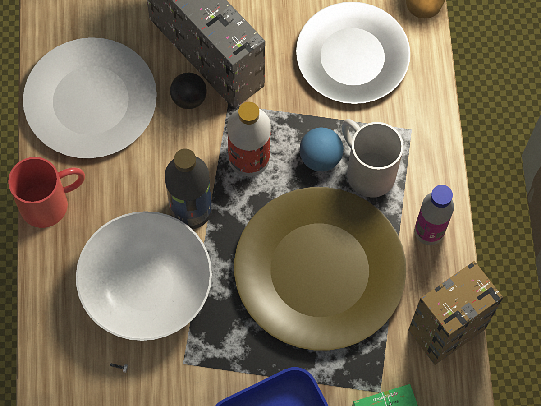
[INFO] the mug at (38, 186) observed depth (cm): 209
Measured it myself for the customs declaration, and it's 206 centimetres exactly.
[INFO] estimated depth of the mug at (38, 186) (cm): 206
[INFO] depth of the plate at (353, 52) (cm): 215
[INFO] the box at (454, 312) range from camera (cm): 184
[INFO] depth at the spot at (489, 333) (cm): 283
